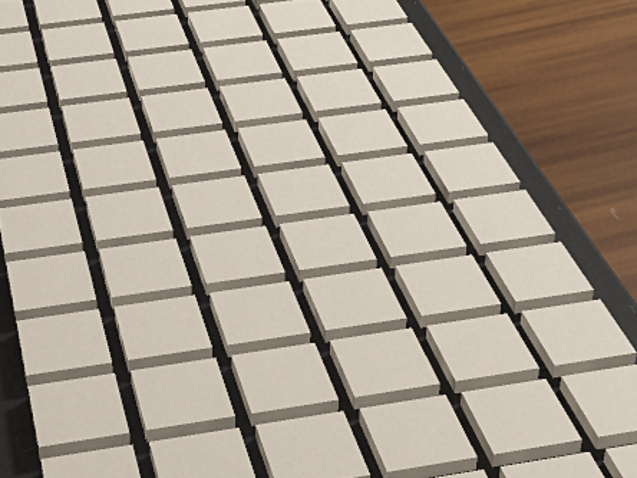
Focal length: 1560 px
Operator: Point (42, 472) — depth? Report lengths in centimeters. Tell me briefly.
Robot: Close to 27 cm.
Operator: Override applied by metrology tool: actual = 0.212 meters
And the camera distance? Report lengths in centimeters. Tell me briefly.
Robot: It's 21.2 cm away.
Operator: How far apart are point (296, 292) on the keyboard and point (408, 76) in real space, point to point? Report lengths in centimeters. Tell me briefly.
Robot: Straight line: 6.6 cm.
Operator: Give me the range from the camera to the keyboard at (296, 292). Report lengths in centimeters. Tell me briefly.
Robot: The depth is 24.5 cm.
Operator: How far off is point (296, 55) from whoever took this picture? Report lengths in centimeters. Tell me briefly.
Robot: Depth: 30 cm.
